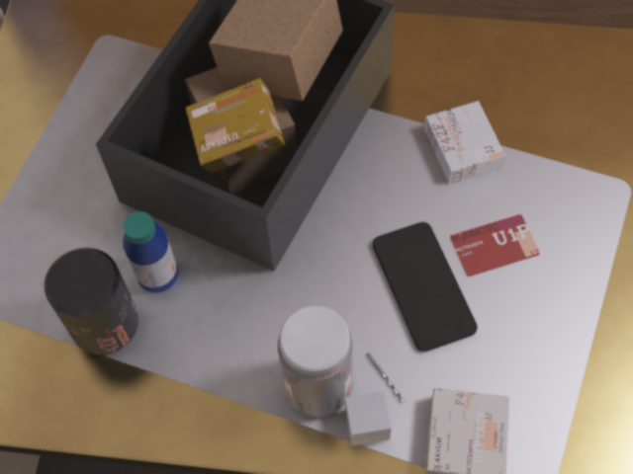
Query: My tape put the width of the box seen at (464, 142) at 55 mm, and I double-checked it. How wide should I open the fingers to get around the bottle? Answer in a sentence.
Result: The physical width of the bottle comes out to 35 mm.
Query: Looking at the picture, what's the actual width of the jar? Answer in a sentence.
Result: The width of the jar is 54 mm.
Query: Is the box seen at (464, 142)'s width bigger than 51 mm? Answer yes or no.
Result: yes
